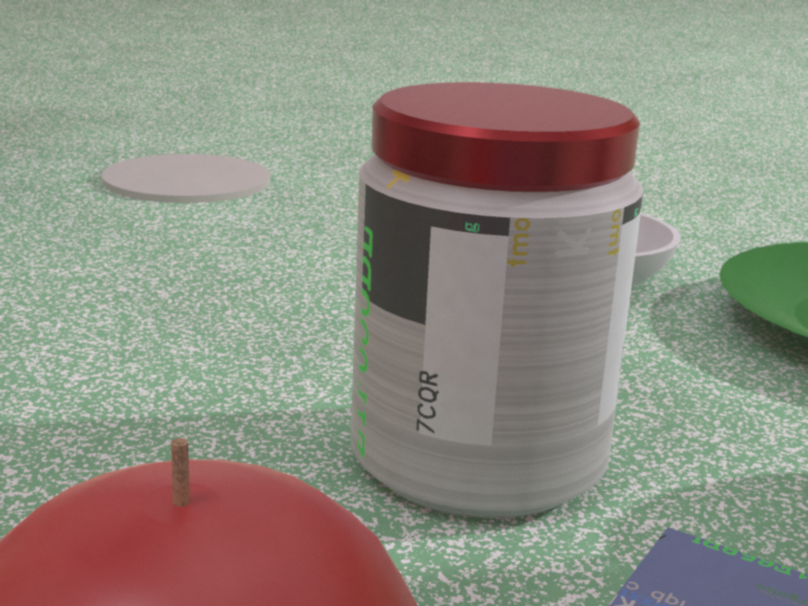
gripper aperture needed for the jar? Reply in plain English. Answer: The jar measures 74 millimetres across.
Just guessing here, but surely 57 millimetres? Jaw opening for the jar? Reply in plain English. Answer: The jar measures 74 millimetres across.
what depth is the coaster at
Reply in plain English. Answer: The range from the camera to the coaster is 603 millimetres.
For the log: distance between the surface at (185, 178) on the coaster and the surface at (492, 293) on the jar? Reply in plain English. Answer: Measured point to point, the surface at (185, 178) on the coaster and the surface at (492, 293) on the jar are 367 millimetres apart.
